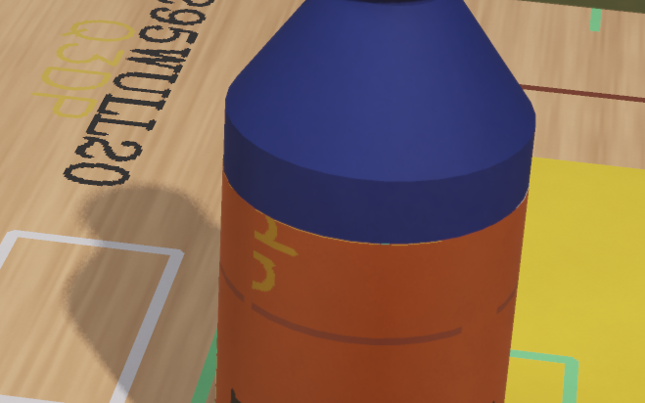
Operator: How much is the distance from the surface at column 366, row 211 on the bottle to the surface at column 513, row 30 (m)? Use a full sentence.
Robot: Between the surface at column 366, row 211 on the bottle and the surface at column 513, row 30, the distance is 0.331 m.
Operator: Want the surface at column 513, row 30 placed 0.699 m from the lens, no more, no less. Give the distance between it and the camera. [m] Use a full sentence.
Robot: The surface at column 513, row 30 is at a depth of 0.745 m.
